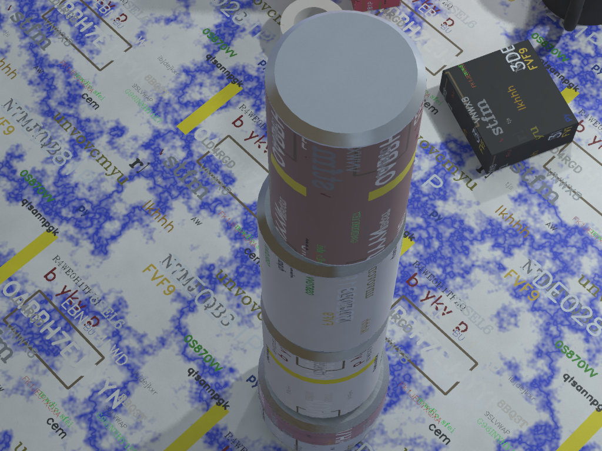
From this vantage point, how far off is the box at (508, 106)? 37.7 in.
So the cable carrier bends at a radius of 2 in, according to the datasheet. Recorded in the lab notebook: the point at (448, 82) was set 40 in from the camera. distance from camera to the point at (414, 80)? 21.2 in.
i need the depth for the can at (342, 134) 20.8 in.
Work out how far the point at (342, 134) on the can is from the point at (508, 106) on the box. 19.7 in.
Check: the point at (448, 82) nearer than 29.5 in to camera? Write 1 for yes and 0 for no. 0
